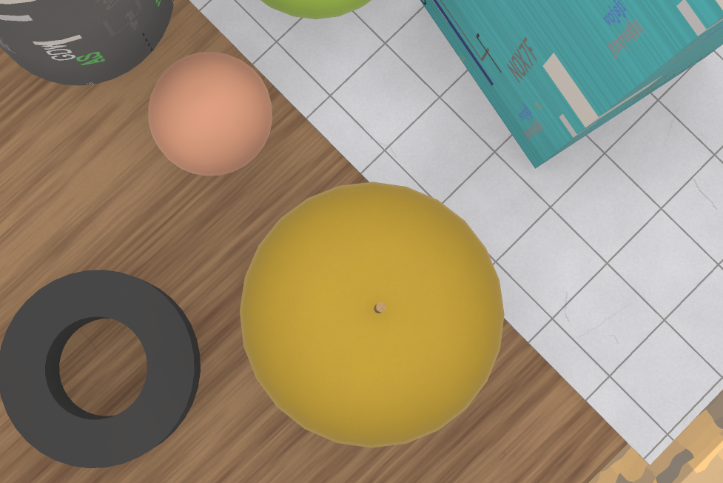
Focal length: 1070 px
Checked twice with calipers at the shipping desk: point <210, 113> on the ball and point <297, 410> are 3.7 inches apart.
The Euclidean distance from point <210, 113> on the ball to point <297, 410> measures 3.7 inches.
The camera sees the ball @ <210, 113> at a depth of 12.8 inches.
